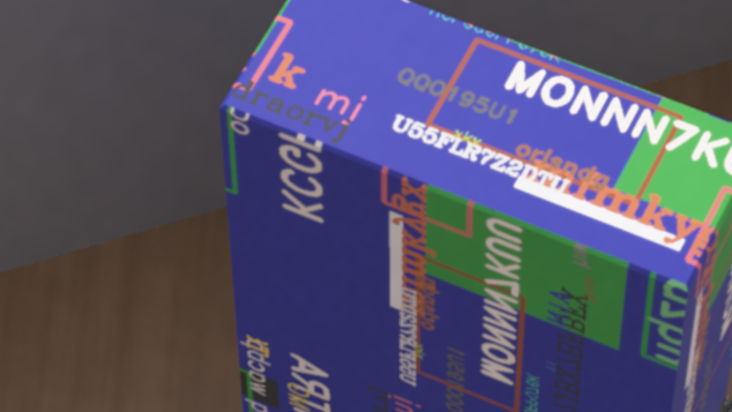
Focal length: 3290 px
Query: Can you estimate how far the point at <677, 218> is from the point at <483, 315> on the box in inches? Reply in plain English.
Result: 2 inches
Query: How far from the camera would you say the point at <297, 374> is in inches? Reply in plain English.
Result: Somewhere near 28 inches.
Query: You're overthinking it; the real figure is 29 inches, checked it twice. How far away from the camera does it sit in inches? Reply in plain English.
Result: The stated value is 29 inches.
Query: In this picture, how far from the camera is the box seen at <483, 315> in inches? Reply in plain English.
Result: 27 inches from the camera.
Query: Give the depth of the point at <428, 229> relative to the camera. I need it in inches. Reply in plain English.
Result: The camera is 26 inches from the point at <428, 229>.
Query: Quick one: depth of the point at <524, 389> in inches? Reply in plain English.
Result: 27 inches.
